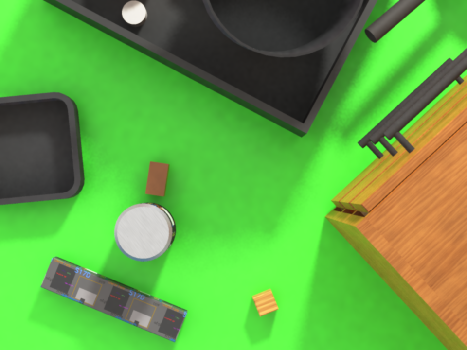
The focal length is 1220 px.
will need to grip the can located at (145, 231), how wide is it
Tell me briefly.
The physical width of the can located at (145, 231) comes out to 0.08 m.
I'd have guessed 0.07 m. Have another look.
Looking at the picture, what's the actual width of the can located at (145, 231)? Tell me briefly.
Edge to edge, the can located at (145, 231) spans 0.08 m.
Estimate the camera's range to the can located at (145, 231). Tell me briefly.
Measured from the camera, the can located at (145, 231) is 1.55 m away.
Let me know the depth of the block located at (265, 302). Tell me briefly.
The block located at (265, 302) is at a depth of 1.63 m.
